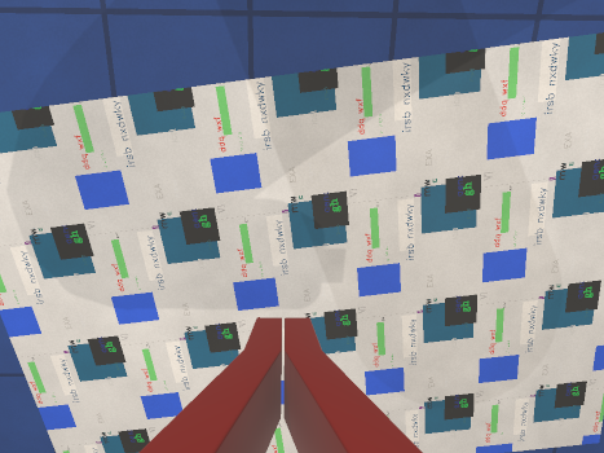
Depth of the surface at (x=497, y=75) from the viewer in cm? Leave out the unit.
16.2

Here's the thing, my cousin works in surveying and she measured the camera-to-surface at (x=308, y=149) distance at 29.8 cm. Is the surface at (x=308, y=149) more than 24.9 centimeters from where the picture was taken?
Yes

